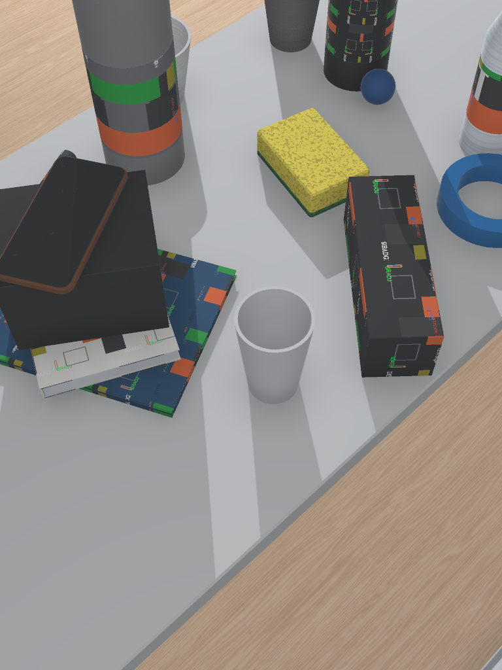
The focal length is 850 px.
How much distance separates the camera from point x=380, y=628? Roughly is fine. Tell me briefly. The z-distance from the camera to point x=380, y=628 is 130 centimeters.
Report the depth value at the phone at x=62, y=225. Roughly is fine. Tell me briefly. In camera coordinates, the phone at x=62, y=225 has a depth of 72 centimeters.
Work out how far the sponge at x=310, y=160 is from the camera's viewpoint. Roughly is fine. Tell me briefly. Measured from the camera, the sponge at x=310, y=160 is 89 centimeters away.
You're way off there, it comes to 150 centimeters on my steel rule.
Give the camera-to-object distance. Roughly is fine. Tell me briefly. The sponge at x=310, y=160 has a depth from the camera of 150 centimeters.
